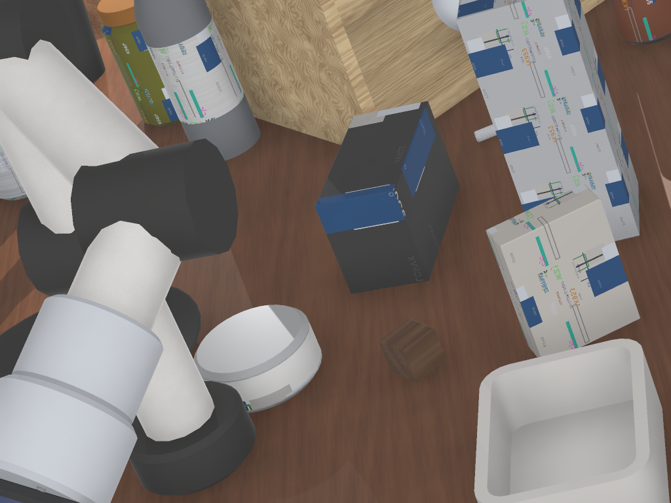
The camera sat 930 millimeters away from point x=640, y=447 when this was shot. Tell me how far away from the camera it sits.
930 millimeters.
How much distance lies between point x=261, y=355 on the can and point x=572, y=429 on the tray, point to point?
201 millimeters.
